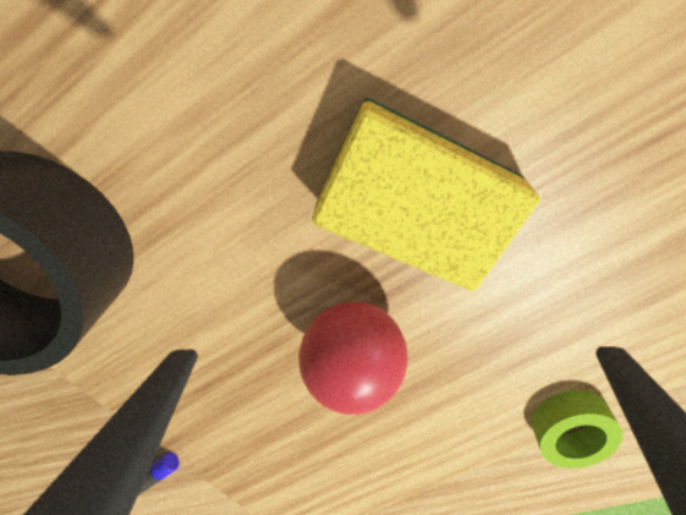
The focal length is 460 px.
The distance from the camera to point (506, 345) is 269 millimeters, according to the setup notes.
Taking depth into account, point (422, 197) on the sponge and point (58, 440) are 305 millimeters apart.
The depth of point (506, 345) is 269 millimeters.
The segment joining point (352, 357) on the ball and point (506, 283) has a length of 97 millimeters.
